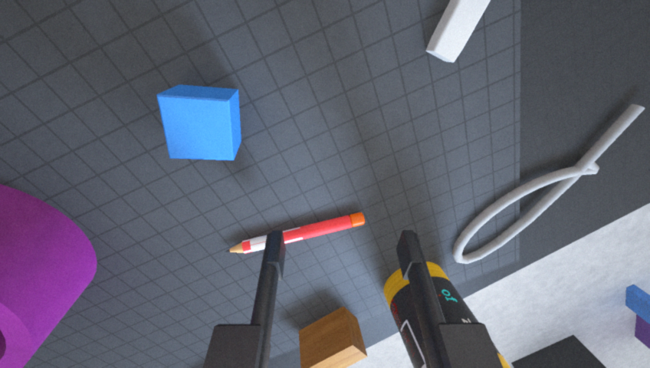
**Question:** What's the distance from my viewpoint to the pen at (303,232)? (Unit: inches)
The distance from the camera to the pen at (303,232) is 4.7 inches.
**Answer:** 4.7 inches, as you mentioned.

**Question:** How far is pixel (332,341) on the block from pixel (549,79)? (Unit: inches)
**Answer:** I get 6.6 inches.

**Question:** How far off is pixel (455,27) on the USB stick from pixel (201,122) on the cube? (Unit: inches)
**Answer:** I get 3.4 inches.

